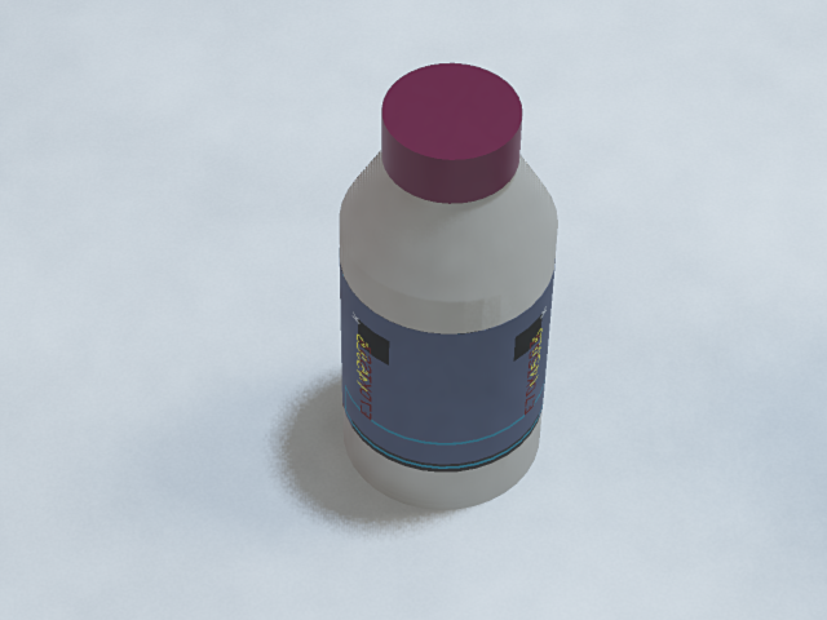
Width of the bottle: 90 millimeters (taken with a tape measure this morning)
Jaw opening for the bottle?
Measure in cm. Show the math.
Actual span = 9.0 cm (given)
Answer: 9.0 cm
